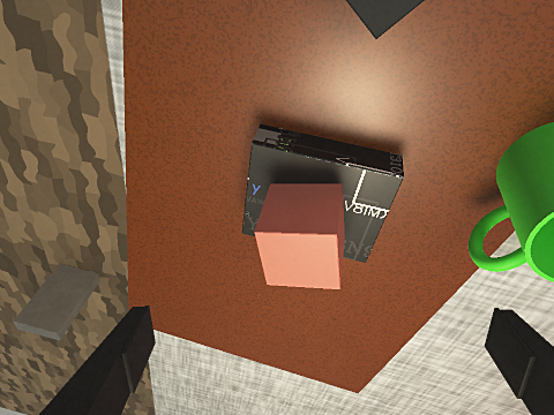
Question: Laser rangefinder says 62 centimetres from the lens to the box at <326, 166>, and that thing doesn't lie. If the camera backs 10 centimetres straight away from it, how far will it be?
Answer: 72 centimetres.

